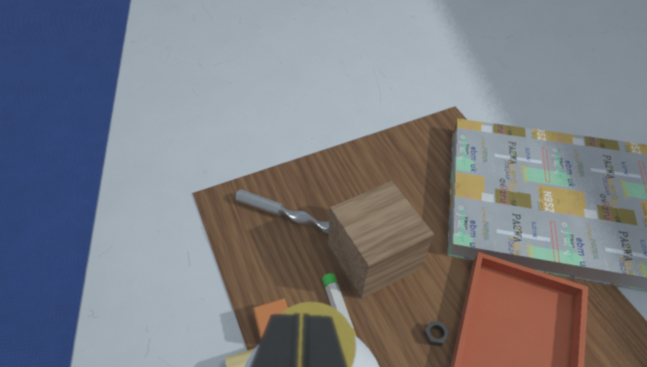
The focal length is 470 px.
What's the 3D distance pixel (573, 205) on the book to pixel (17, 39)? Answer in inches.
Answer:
94.5 inches
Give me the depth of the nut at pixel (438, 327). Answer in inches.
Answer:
14.5 inches
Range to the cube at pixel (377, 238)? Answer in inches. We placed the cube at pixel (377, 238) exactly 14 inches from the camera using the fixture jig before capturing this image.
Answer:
14 inches
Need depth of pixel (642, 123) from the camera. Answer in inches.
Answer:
20.4 inches
